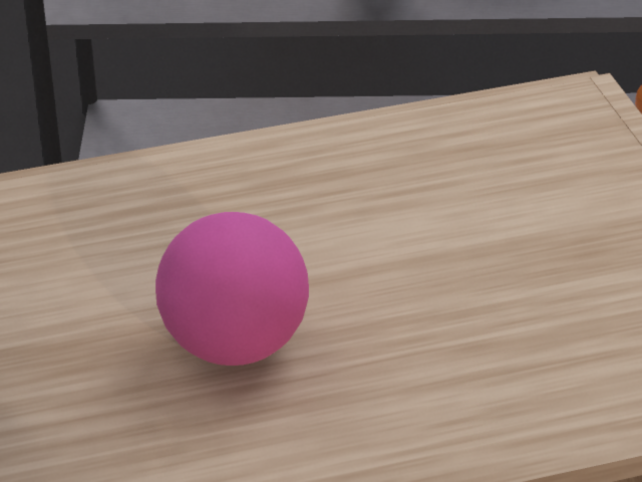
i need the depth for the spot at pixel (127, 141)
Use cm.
~231.7 cm
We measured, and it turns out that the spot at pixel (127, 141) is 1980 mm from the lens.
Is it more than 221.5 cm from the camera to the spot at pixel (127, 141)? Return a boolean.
False
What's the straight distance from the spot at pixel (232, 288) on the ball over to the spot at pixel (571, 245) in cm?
~9.8 cm
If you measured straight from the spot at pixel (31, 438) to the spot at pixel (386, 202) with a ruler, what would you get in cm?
~11.6 cm
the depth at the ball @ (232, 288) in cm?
~41.6 cm
